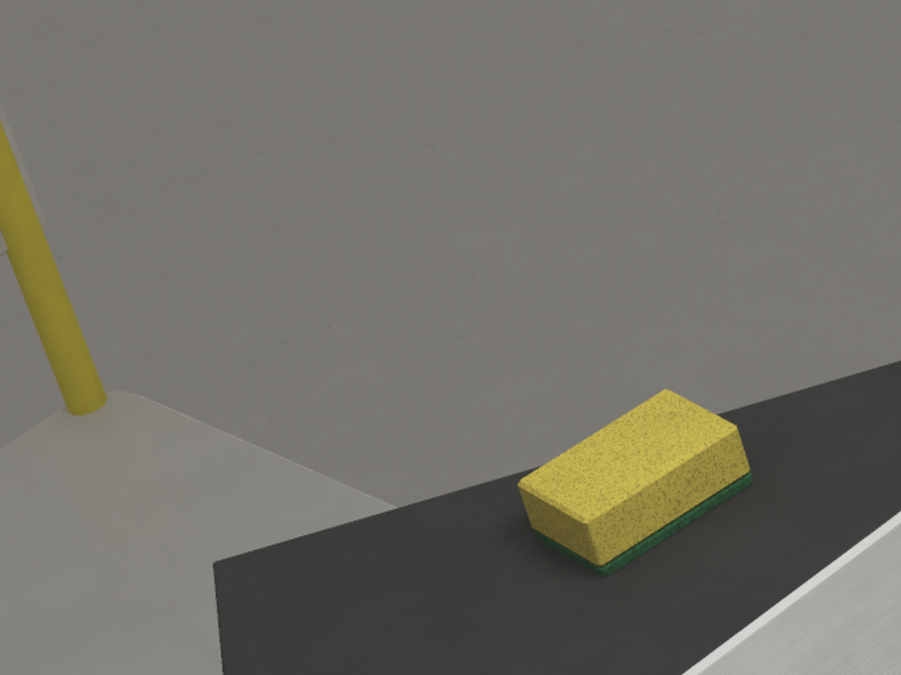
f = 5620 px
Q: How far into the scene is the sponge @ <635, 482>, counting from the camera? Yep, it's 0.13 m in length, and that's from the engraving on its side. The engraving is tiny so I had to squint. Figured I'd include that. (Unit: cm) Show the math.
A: Real span = 13.0 cm, as given
Edges: (541, 541), (730, 423)
Apparent span = √((730 − 541)² + (541 − 423)²) = 223 px
Depth = focal length × real span ÷ apparent span = 5620 × 13.0 ÷ 223 = 327.6 cm
